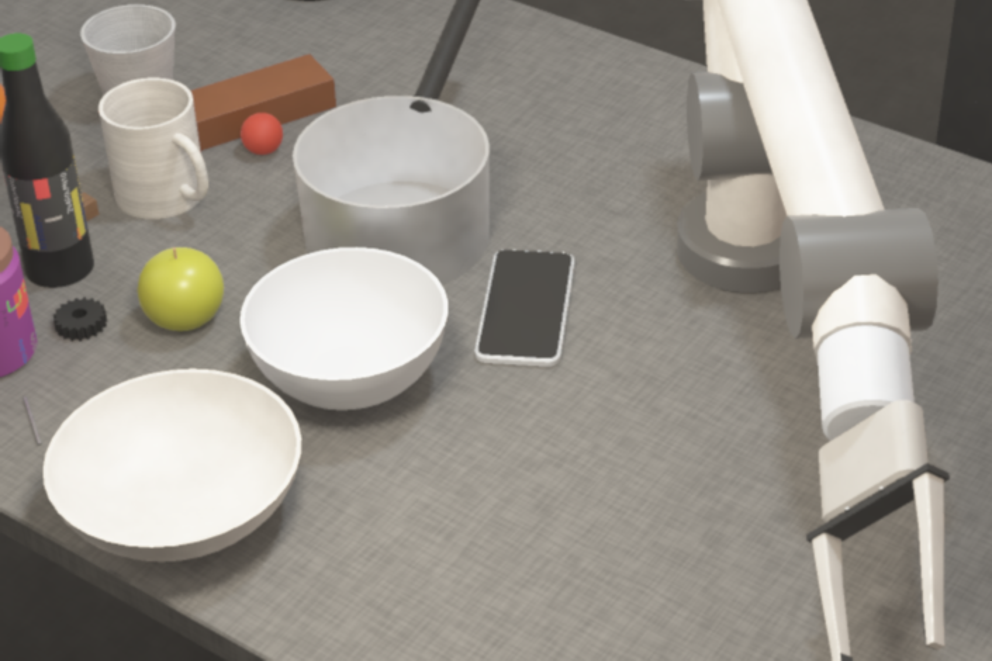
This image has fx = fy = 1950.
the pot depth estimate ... 5.9 ft
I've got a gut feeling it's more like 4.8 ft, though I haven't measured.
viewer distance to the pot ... 5.9 ft
